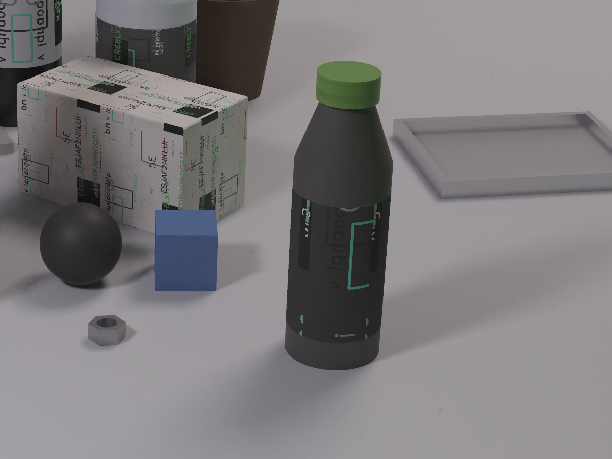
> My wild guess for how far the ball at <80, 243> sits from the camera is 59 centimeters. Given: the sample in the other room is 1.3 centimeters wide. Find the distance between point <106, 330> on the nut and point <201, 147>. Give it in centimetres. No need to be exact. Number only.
15
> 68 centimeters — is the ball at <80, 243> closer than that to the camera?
no
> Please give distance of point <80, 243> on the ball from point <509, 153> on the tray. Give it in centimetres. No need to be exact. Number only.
33
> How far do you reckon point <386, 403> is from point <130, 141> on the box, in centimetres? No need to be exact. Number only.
24
